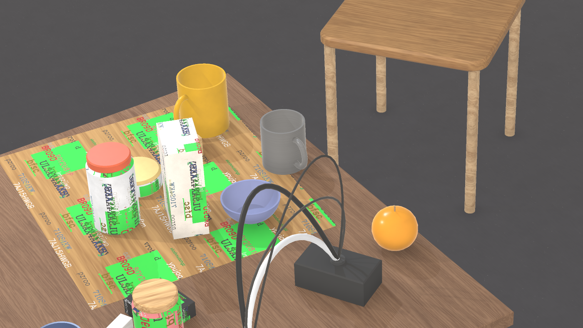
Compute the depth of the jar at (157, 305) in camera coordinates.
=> 7.1 feet
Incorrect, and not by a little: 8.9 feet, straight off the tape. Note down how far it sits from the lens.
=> 8.9 feet
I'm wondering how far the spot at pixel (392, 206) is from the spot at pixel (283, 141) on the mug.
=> 1.1 feet
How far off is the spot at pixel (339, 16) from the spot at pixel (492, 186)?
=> 2.5 feet
